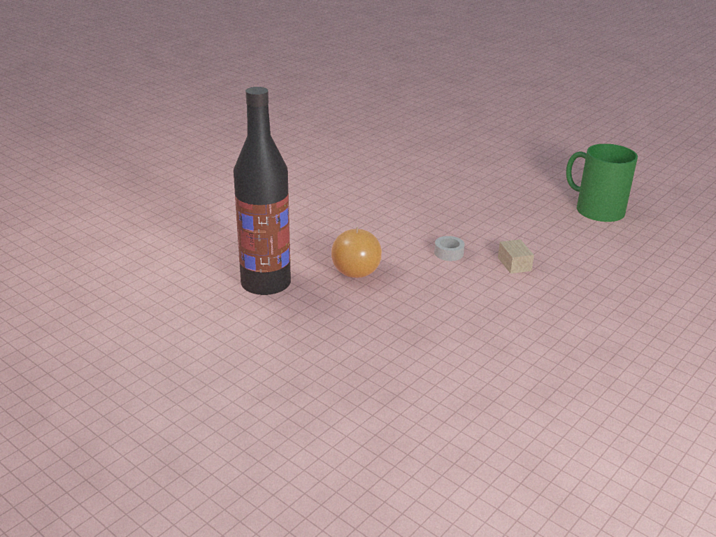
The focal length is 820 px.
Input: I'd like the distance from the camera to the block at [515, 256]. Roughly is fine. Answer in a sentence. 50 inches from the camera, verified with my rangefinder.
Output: No need to estimate: it's 50 inches.
